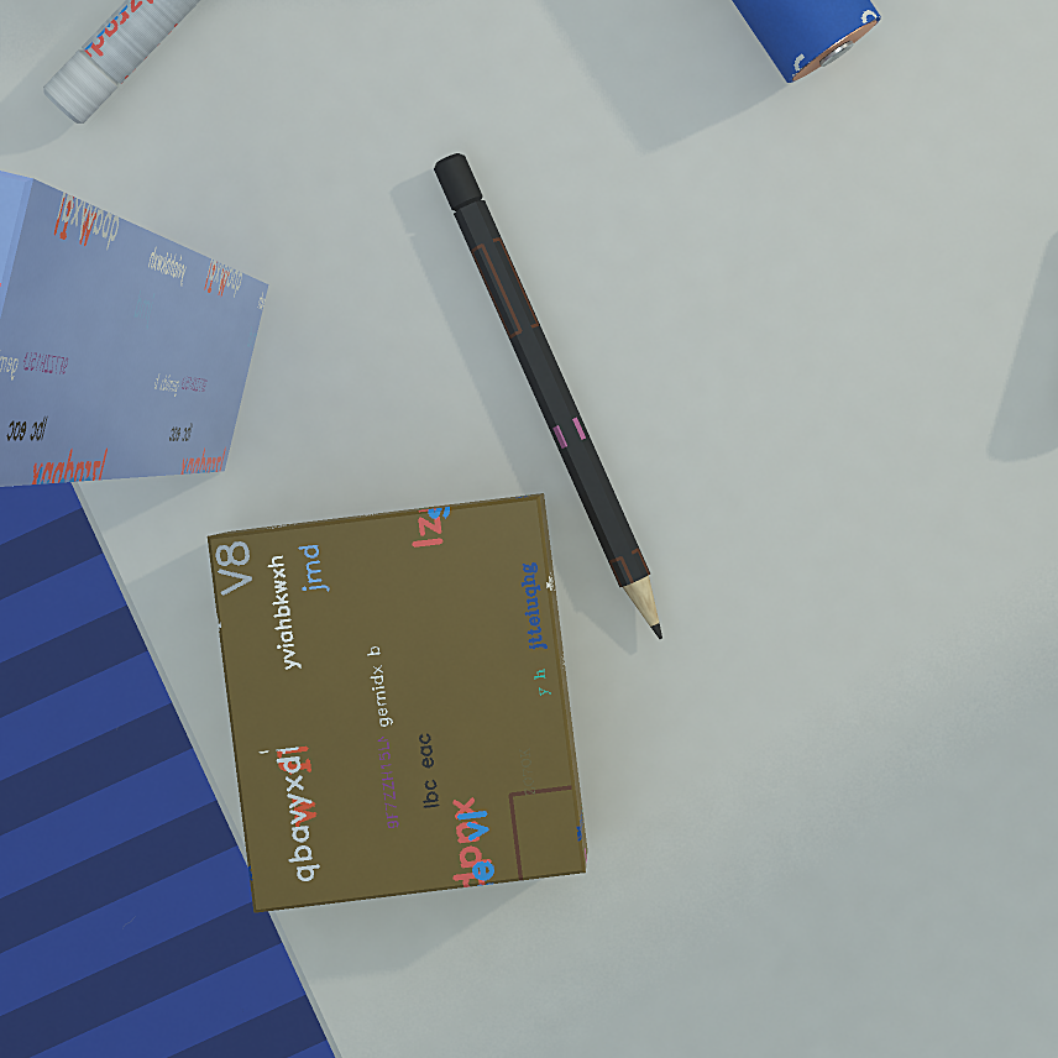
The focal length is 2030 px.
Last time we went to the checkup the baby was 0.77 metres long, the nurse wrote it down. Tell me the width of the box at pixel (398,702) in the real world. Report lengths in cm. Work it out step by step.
Depth ~ 45.8 cm
Edges: (230, 723), (566, 682)
Size in pixels = sqrt((566 - 230)**2 + (723 - 682)**2) = 338 px
Physical size = depth * size in pixels / focal length = 45.8 * 338 / 2030 = 7.6 cm
